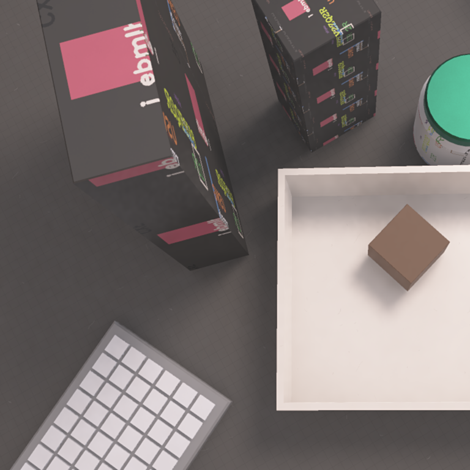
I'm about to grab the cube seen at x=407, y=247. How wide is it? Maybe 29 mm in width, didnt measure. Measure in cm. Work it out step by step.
Distance from the camera ≈ 65.3 cm
Endpoints: (385, 227), (429, 267)
Apparent span = √((429 − 385)² + (267 − 227)²) = 59 px
Focal length ≈ 770 px
Real span = distance from the camera × apparent span ÷ focal length = 65.3 × 59 ÷ 770 = 5.0 cm
